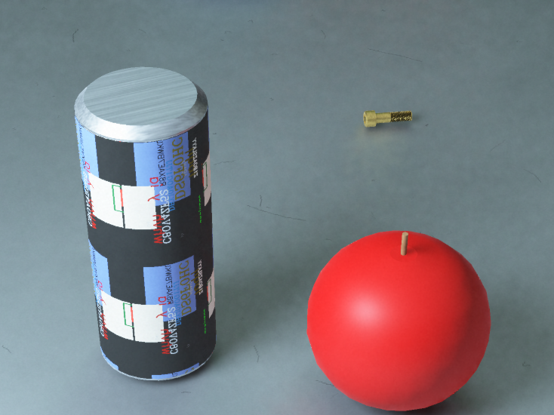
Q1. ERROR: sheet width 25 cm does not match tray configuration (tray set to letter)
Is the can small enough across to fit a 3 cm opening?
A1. No.

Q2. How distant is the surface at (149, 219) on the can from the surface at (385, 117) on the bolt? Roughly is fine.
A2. About 26 cm apart.

